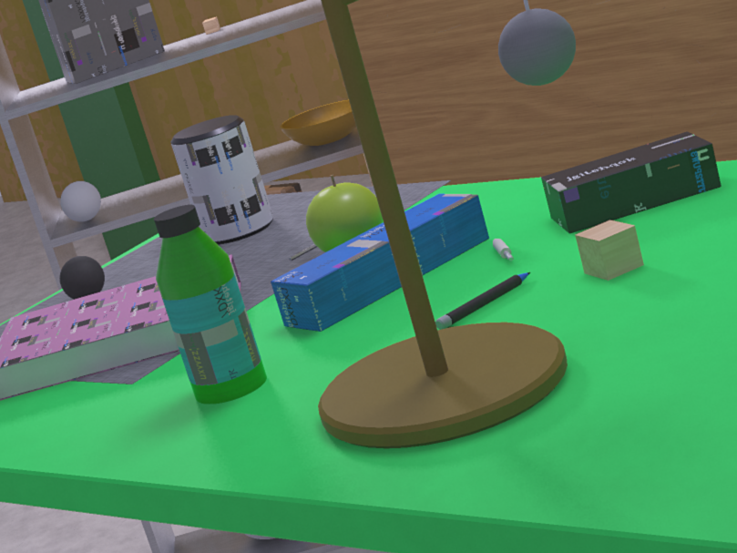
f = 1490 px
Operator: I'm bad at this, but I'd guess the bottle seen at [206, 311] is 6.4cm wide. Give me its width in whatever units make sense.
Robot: ~5.2cm
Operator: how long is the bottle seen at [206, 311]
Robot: ~14.1cm
